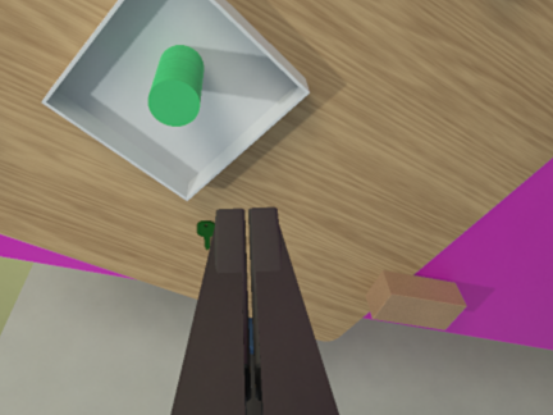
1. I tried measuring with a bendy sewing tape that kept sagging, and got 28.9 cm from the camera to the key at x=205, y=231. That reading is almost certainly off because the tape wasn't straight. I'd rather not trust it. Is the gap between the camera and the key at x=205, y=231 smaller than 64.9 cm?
Yes.
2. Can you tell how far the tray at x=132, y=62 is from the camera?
31.3 cm.
